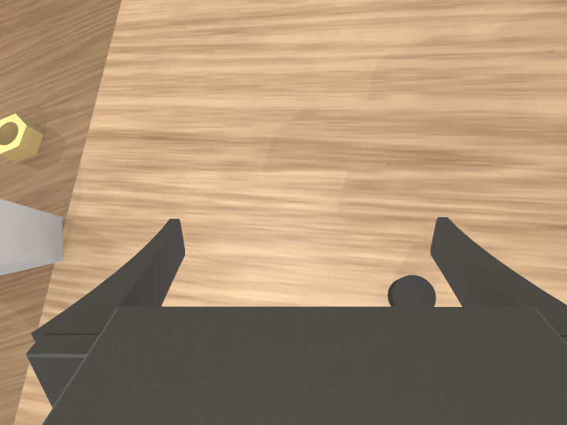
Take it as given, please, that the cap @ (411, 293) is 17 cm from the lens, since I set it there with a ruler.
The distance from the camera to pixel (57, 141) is 27 cm.
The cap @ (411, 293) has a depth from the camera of 17 cm.
